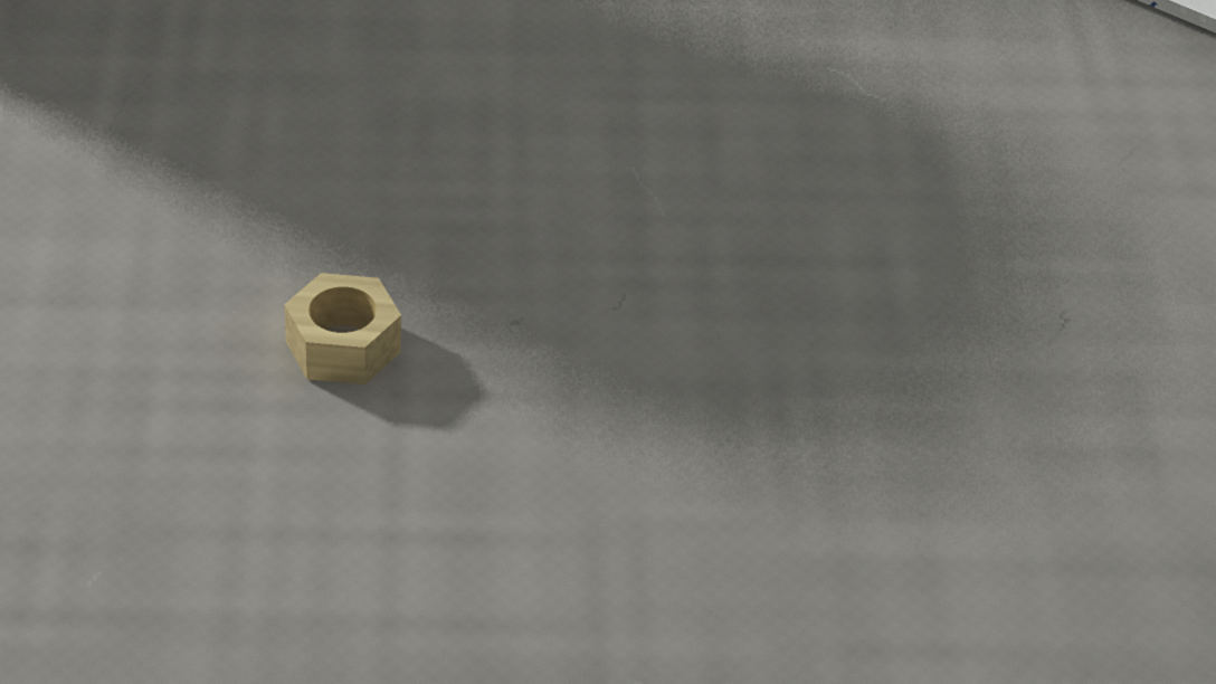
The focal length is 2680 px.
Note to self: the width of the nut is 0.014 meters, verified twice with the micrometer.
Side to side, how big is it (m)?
0.014 meters.

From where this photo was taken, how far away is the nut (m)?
About 0.333 meters.

